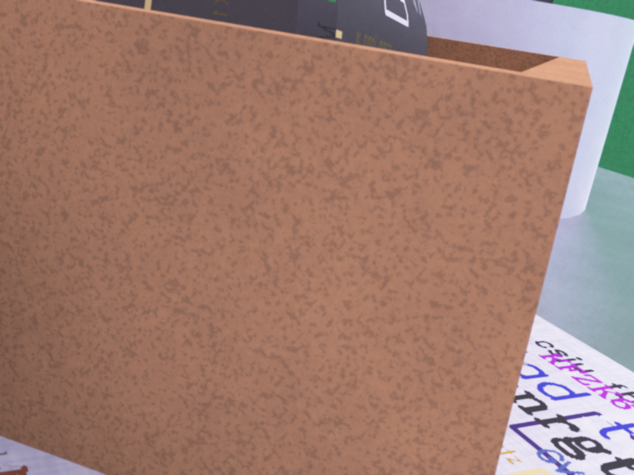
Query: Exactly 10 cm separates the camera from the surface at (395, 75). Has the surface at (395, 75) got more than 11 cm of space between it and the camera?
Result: No.
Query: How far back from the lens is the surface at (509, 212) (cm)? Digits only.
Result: 10
